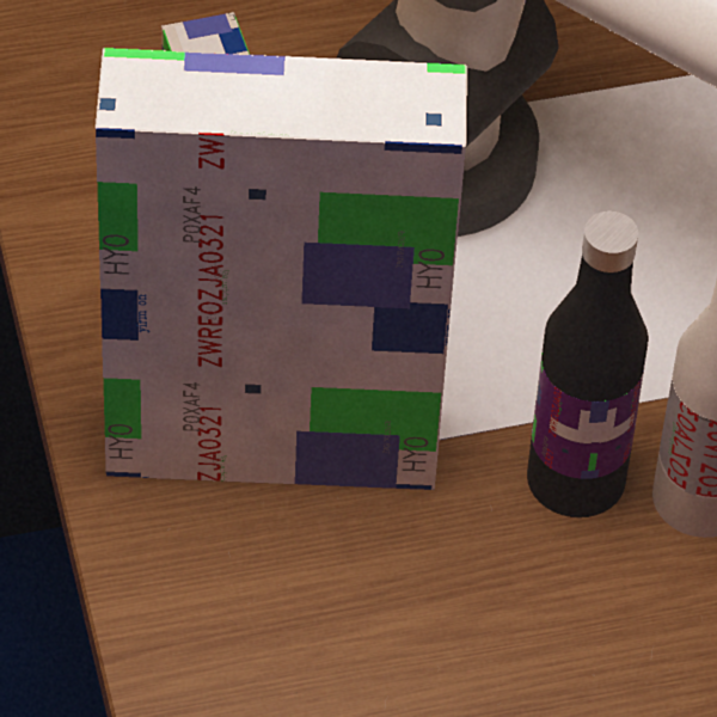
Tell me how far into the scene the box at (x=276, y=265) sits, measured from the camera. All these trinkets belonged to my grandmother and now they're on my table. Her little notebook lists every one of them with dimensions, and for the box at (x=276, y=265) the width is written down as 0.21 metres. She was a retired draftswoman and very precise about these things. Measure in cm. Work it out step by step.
True span: about 21.0 cm (given)
Edge pixels: (100, 261), (453, 278)
Apparent span = sqrt((453 - 100)^2 + (278 - 261)^2) = 353 px
Focal length: about 3640 px
Distance = focal length * true span / apparent span = 3640 * 21.0 / 353 = 216.5 cm
